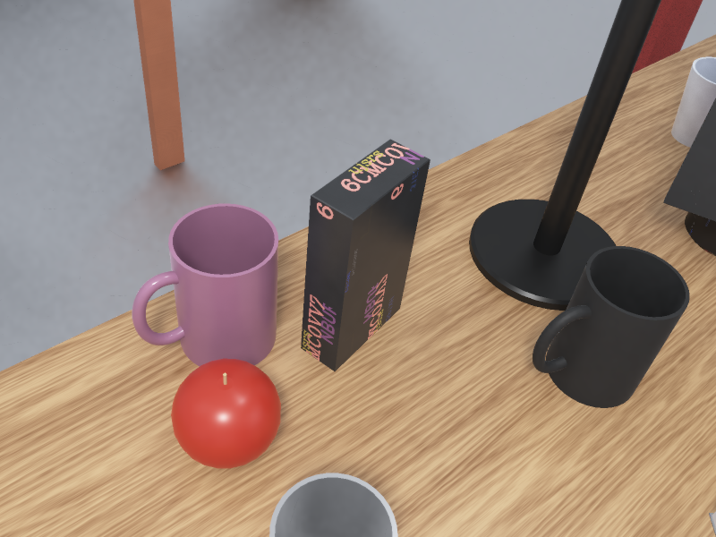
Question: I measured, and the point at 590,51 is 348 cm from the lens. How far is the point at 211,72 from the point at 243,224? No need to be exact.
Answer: 249 cm

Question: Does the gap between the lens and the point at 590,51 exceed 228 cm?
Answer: yes

